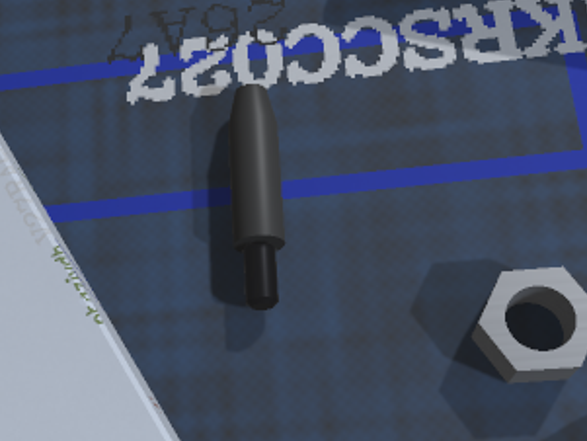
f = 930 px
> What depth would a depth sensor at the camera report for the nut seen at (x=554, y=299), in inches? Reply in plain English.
In camera coordinates, the nut seen at (x=554, y=299) has a depth of 6 in.
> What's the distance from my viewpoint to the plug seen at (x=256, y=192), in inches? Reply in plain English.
The camera is separated from the plug seen at (x=256, y=192) by 6.2 in.
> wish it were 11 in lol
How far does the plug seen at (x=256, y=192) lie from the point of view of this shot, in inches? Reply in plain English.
The plug seen at (x=256, y=192) has a depth from the camera of 6.2 in.
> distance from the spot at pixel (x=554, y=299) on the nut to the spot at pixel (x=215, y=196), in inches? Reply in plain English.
The direct distance between the spot at pixel (x=554, y=299) on the nut and the spot at pixel (x=215, y=196) works out to 2.3 in.
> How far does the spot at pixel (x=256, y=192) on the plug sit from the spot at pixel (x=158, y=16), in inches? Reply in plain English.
The direct distance between the spot at pixel (x=256, y=192) on the plug and the spot at pixel (x=158, y=16) works out to 1.9 in.
